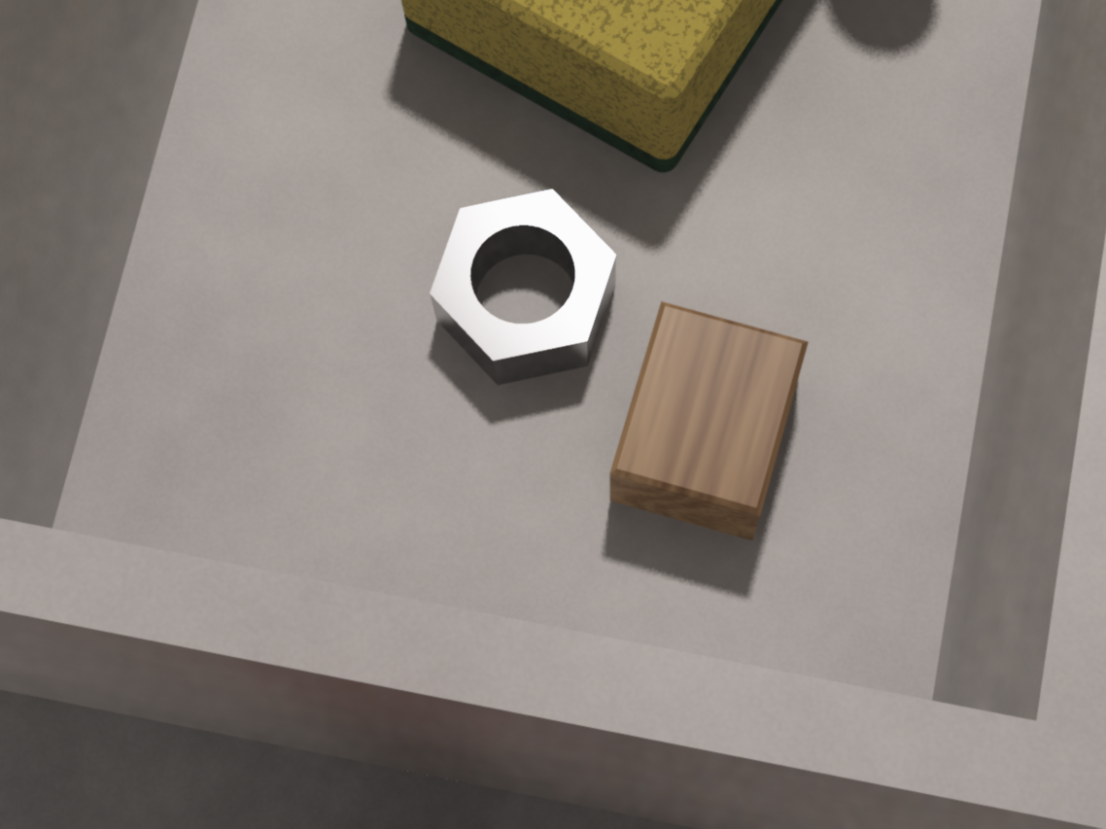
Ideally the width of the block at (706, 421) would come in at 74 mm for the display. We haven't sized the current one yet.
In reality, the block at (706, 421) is 29 mm wide.
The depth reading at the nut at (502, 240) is 419 mm.
